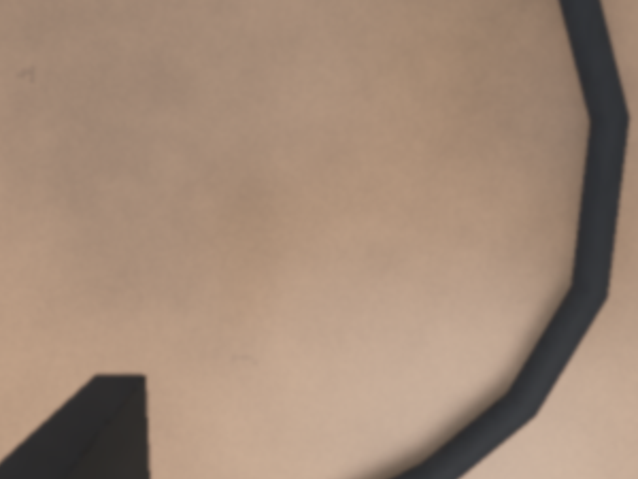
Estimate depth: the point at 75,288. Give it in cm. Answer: roughly 18.1 cm
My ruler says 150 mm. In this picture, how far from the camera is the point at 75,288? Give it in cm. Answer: 15 cm
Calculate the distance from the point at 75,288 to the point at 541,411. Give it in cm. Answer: roughly 7.1 cm
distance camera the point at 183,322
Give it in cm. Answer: roughly 14.9 cm
